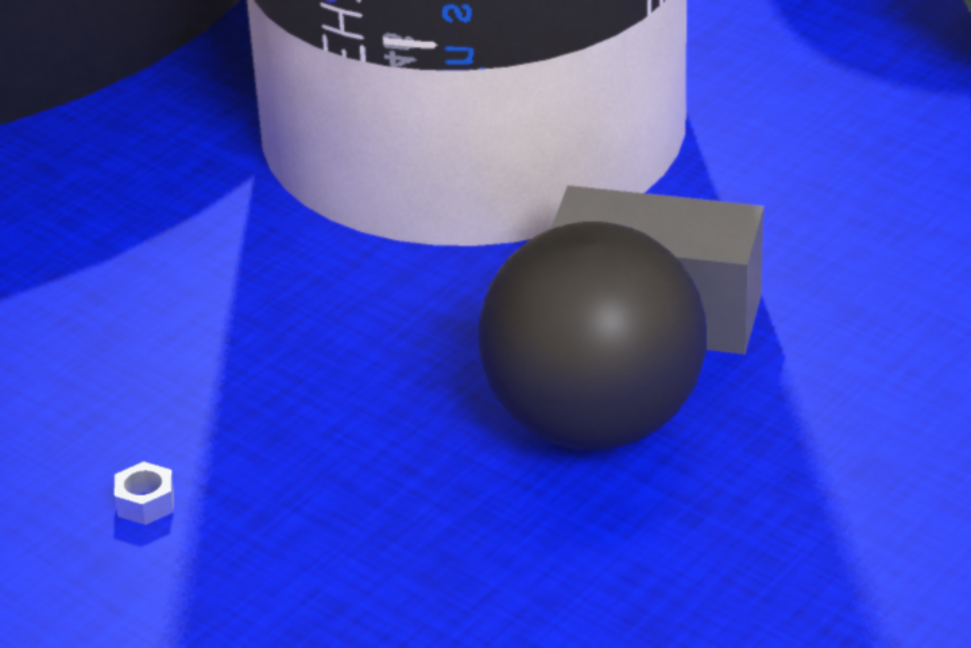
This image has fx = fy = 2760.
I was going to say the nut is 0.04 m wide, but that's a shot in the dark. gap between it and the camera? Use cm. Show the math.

Physical span ≈ 1.0 cm
Edges: (115, 493), (173, 493)
Span in pixels = 173 - 115 = 58 px
Distance from the camera = focal length · physical span / span in pixels = 2760 · 1.0 / 58 = 47.6 cm
